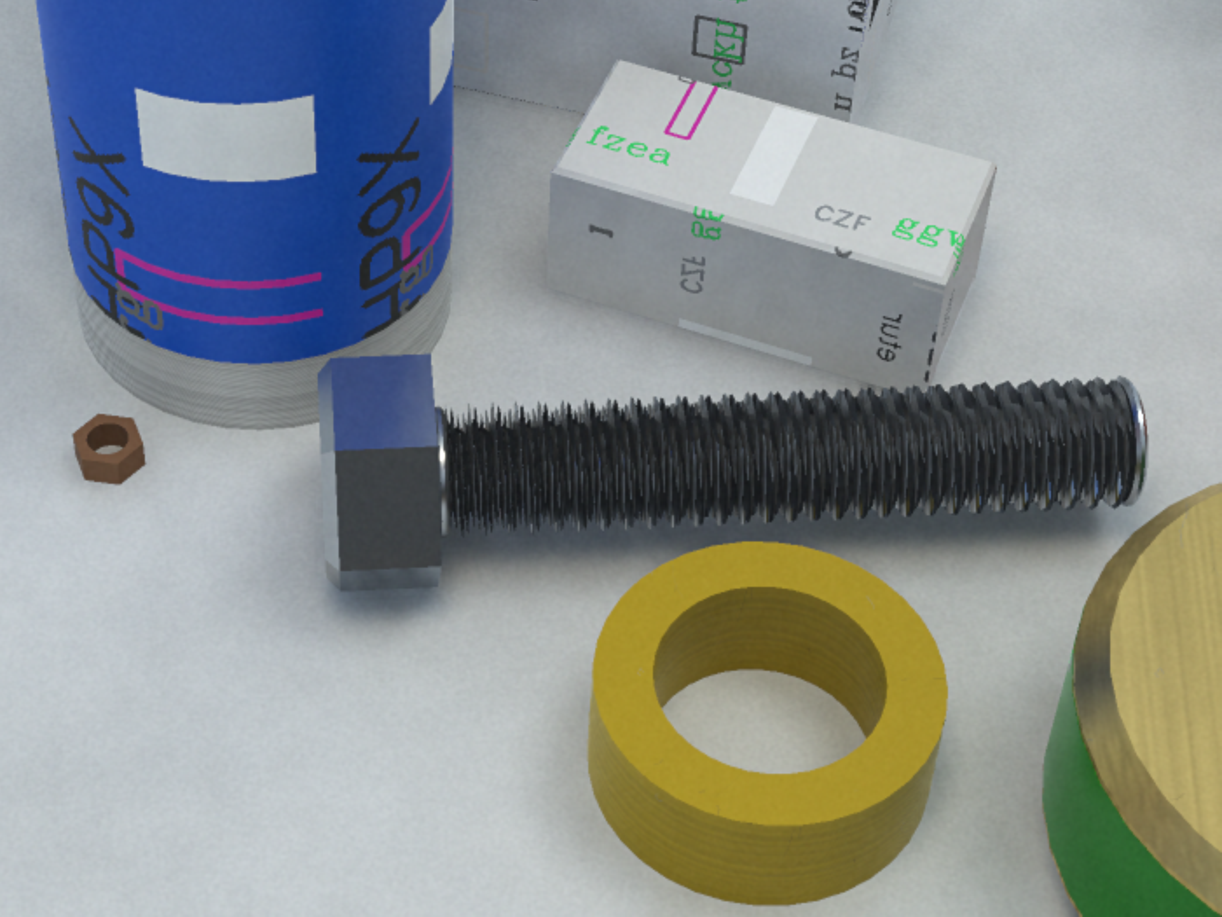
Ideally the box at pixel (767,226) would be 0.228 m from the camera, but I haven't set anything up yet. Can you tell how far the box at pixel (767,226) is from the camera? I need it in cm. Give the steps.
Actual size ≈ 6.9 cm
Edges: (555, 169), (970, 284)
Apparent size = √((970 − 555)² + (284 − 169)²) = 431 px
Focal length ≈ 2820 px
Distance = focal length × actual size / apparent size = 2820 × 6.9 / 431 = 45.1 cm
